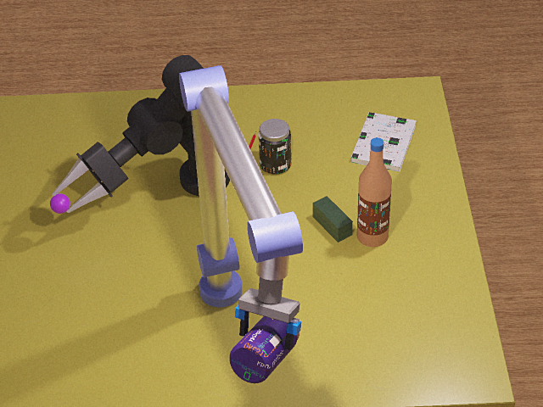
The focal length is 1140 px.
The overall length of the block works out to 0.12 m.
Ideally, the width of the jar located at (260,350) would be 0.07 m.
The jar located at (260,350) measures 0.08 m across.
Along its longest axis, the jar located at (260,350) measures 0.13 m.
